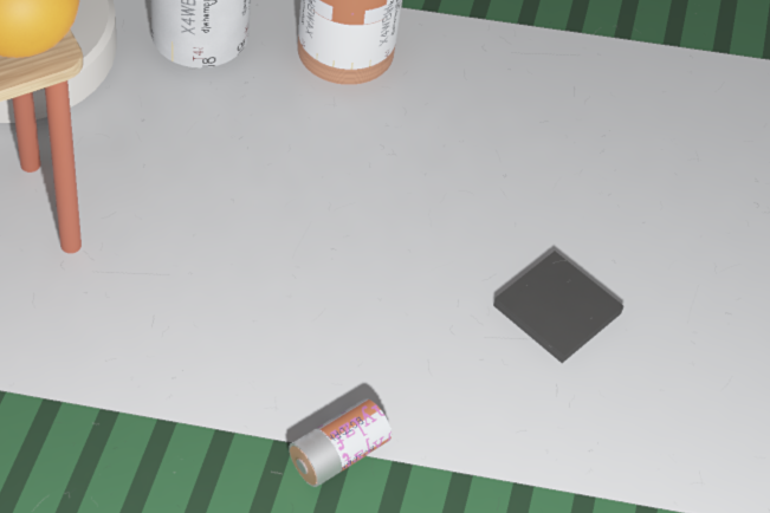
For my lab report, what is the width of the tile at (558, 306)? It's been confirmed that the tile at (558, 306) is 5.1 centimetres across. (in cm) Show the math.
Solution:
Actual span = 5.1 cm (as stated)
There's nothing to calculate: the width is 5.1 cm.
